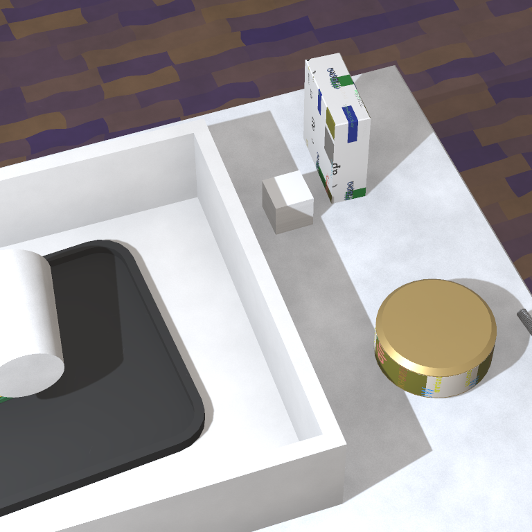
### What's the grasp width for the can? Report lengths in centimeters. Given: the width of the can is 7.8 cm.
7.8 cm

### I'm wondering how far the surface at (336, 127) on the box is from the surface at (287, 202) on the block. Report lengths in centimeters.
Straight line: 6.5 cm.

